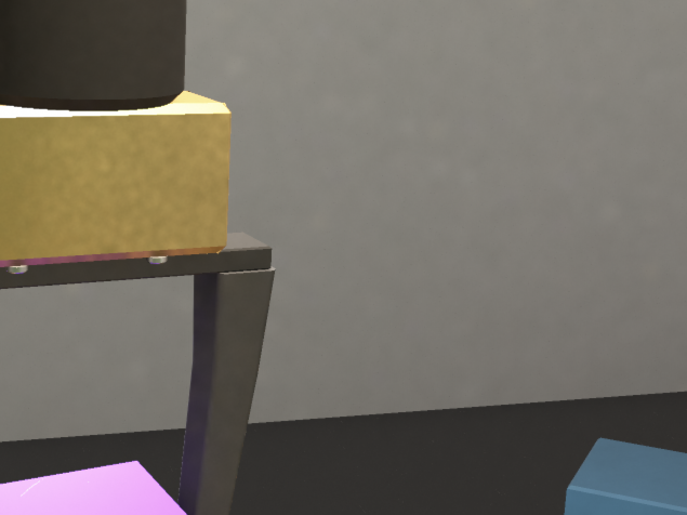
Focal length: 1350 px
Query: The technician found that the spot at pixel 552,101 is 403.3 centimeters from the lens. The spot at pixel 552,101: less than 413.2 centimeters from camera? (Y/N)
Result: Y
